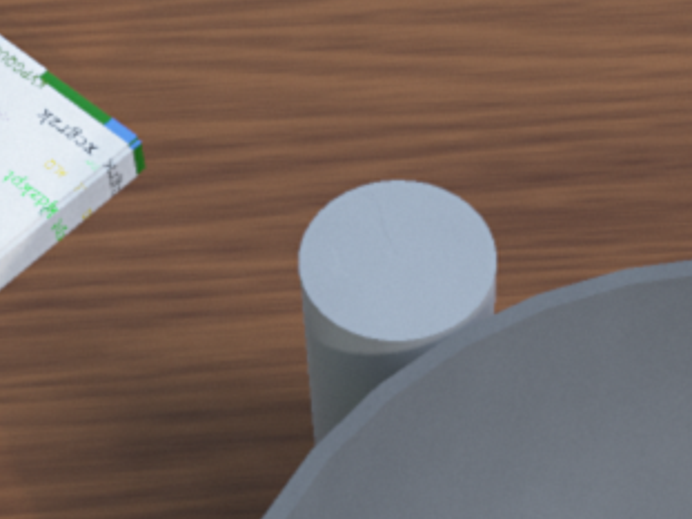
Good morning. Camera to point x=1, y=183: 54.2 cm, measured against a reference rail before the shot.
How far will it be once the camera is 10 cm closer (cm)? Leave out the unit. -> 44.2
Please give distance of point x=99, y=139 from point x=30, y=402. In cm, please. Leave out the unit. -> 7.1
